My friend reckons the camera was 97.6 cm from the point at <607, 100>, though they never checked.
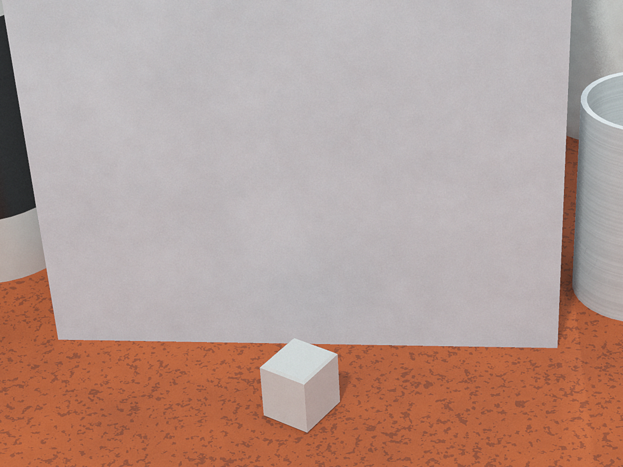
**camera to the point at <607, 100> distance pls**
80 cm

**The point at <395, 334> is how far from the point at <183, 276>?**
11.2 cm

